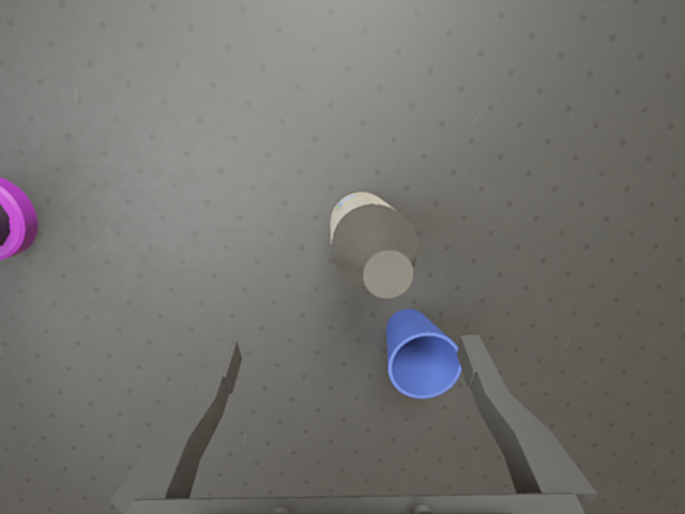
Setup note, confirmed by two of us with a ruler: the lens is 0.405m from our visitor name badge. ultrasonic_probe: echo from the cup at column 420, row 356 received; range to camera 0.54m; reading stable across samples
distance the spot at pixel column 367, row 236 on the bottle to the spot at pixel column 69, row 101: 0.444m
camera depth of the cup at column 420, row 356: 0.54m
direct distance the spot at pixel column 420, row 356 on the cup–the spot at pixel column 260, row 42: 0.487m
